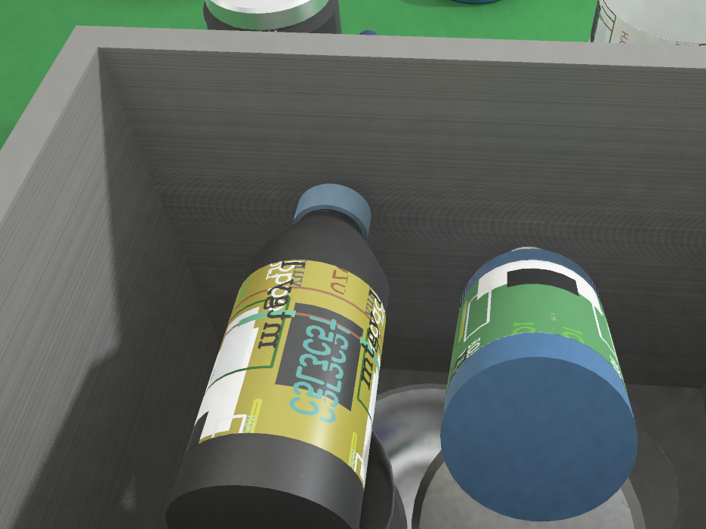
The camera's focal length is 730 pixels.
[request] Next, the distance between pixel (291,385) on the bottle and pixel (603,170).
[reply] Approximately 15.6 centimeters.
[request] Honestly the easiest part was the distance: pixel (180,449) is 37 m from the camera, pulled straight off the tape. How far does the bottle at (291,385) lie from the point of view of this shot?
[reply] Approximately 20.4 centimeters.
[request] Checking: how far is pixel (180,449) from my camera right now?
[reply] I think there's been a mix-up: it looks like 37 centimeters, not 37 m.
